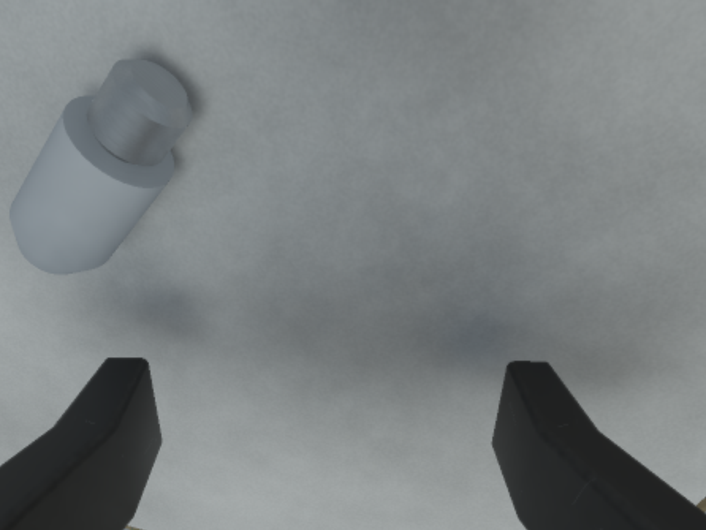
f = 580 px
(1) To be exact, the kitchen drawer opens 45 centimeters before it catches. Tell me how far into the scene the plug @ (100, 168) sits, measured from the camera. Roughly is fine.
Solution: Roughly 10 centimeters.
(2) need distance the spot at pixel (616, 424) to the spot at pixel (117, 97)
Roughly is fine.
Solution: Roughly 13 centimeters.
